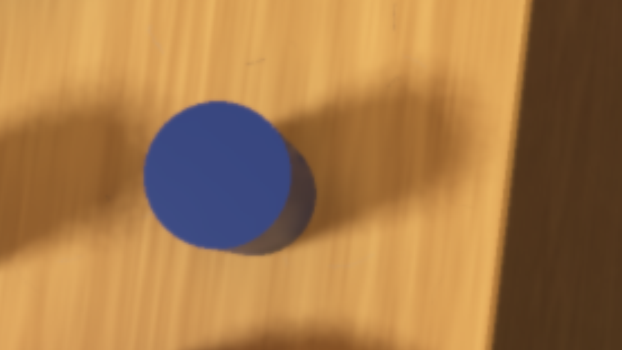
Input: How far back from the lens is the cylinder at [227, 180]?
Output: About 31.5 cm
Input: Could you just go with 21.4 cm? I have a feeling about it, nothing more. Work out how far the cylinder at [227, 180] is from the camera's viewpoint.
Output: About 31.5 cm
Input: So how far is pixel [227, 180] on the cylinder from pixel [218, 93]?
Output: About 7.6 cm
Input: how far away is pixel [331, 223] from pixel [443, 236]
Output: About 3.3 cm
